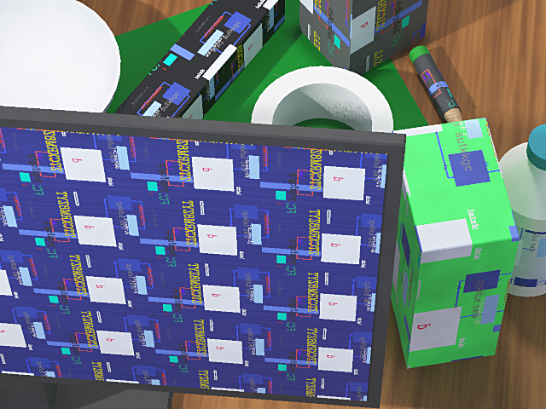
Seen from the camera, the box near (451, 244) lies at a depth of 1171 mm.
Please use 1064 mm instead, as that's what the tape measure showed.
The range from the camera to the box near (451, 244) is 1064 mm.
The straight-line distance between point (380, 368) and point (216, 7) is 370 mm.
